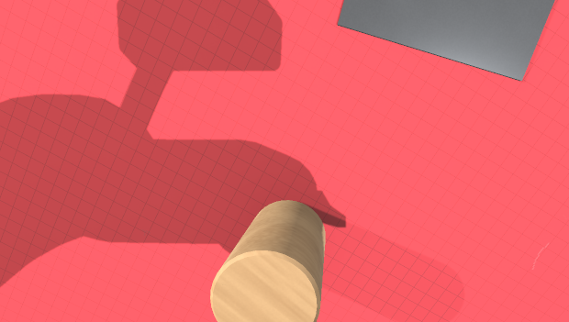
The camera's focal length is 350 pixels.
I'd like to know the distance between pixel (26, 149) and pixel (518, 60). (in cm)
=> approx 26.2 cm
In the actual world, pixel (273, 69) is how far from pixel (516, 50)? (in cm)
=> Straight line: 11.9 cm.
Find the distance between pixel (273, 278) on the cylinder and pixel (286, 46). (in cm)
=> About 11.3 cm.
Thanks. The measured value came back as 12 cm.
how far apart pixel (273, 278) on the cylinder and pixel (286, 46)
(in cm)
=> 12 cm
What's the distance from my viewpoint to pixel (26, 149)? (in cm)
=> Depth: 22.2 cm.
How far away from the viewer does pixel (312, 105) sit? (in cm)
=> It's 19.4 cm away.
